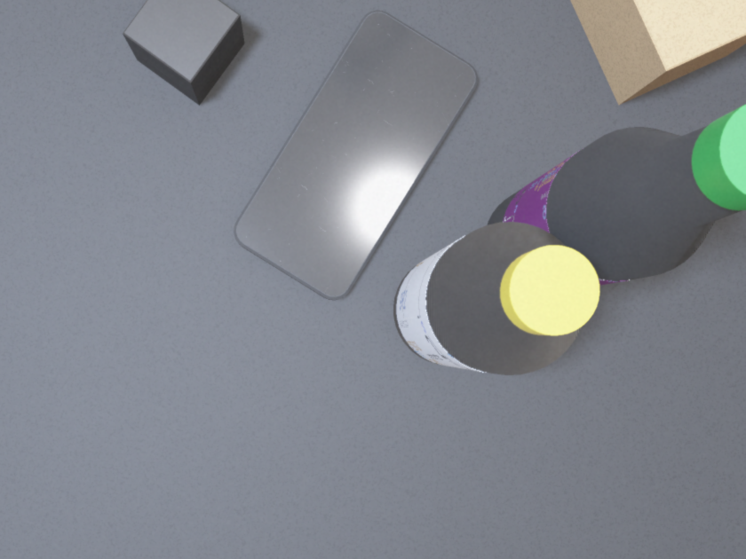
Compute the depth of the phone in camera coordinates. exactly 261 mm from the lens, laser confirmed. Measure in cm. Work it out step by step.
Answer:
Distance = 26.1 cm (from the question)
Answer: 26.1 cm
